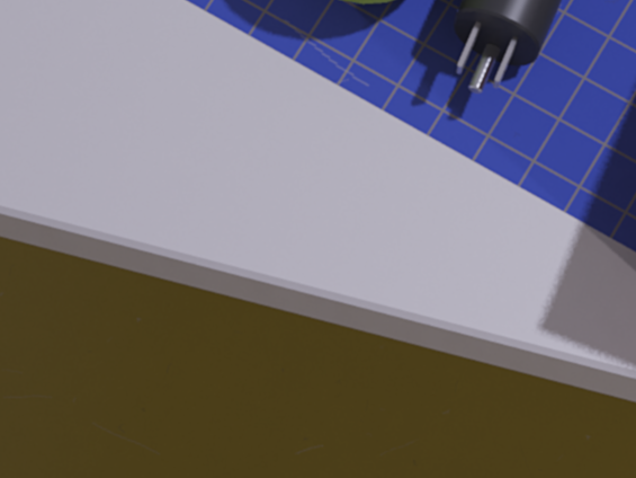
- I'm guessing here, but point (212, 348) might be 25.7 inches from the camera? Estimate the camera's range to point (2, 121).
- approximately 28.8 inches
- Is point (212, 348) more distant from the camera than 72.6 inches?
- no
